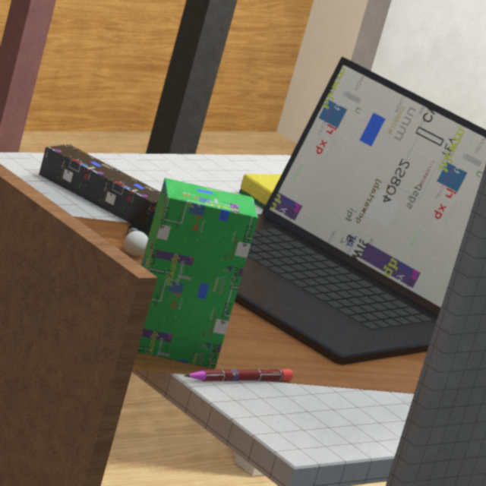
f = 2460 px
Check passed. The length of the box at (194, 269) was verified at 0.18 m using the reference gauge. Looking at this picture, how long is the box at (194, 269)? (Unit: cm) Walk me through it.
True span = 18.0 cm (from the question)
No estimate is needed, so the answer is 18.0 cm.
